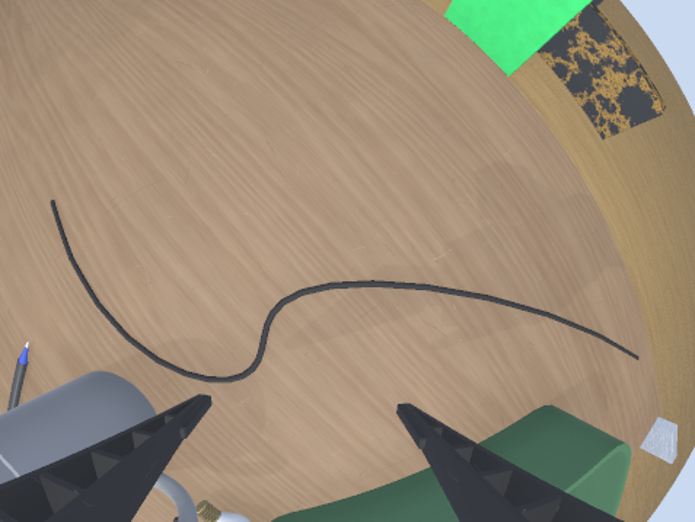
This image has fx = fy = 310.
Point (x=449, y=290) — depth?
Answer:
6.3in
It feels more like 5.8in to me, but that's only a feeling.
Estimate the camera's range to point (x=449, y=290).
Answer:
6.3in
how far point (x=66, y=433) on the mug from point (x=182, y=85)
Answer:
7.4in
